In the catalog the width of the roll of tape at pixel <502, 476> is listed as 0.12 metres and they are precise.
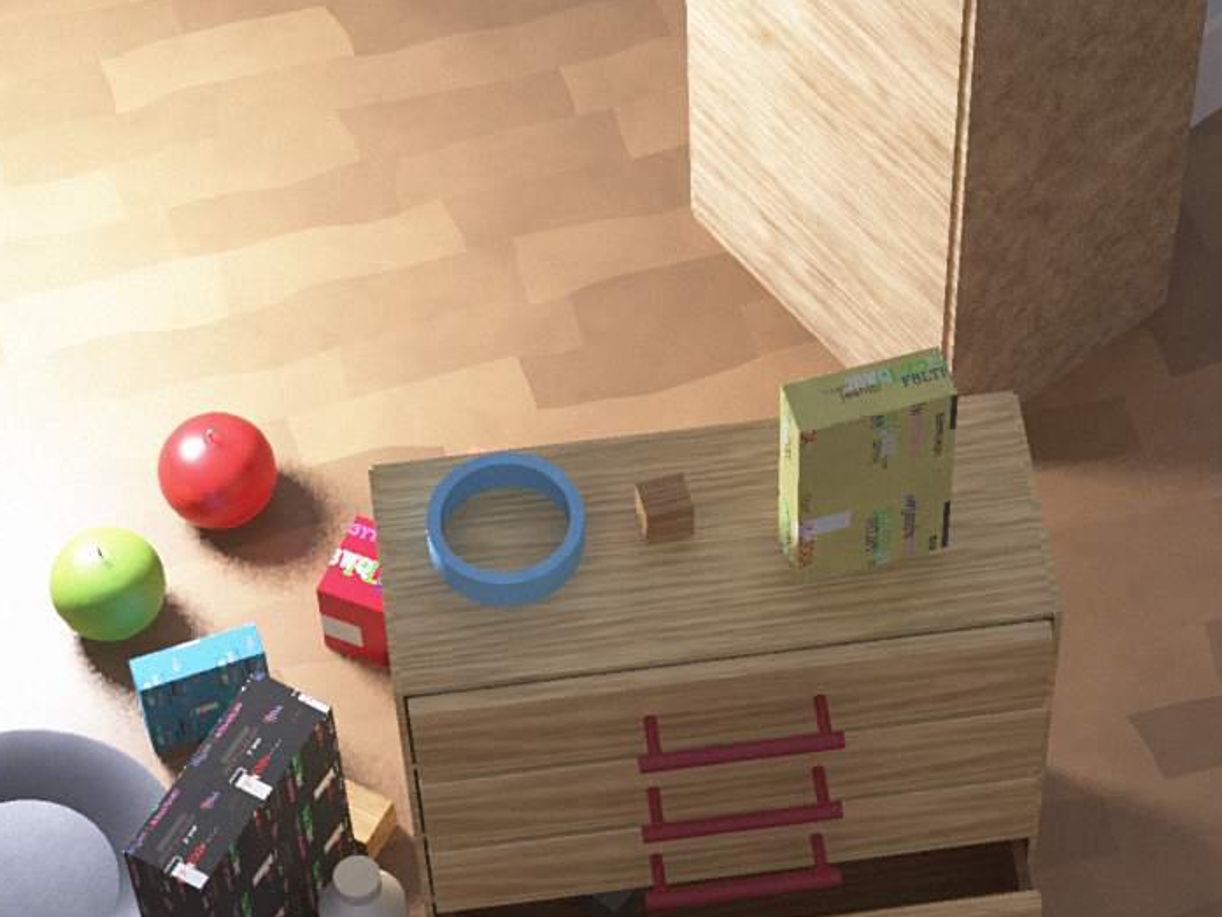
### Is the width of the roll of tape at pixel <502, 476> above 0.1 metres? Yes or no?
yes

